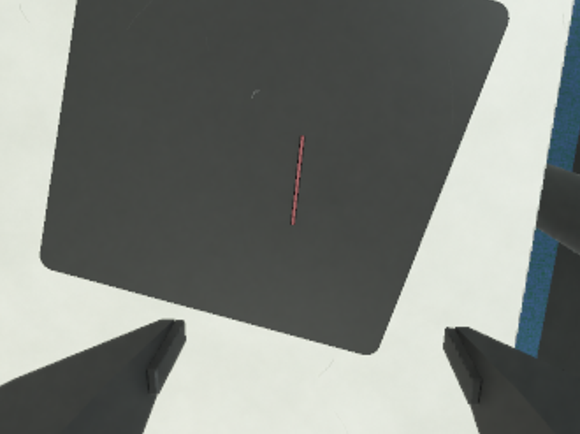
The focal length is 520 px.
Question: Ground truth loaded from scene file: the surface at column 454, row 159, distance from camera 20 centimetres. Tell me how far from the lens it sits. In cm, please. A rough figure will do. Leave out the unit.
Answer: 20

